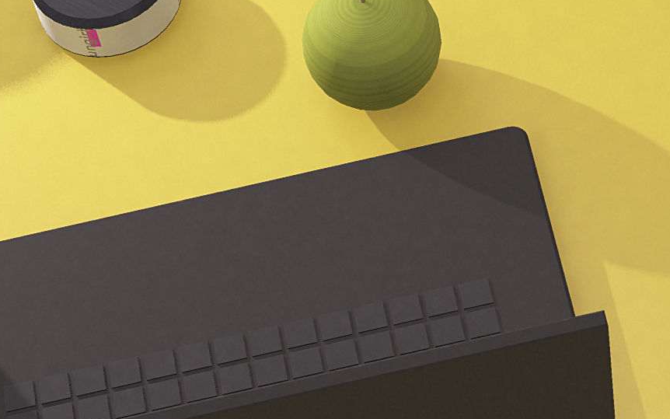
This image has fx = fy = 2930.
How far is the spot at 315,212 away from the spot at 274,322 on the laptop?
~0.07 m
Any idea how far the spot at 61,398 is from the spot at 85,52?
~0.23 m
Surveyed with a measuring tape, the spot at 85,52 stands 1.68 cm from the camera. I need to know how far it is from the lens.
It looks closer to 1.68 m, so I'd double-check that 1.68 cm.
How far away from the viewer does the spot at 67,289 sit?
~1.59 m
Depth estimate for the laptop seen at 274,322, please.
~1.56 m
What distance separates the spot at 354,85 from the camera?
~1.6 m
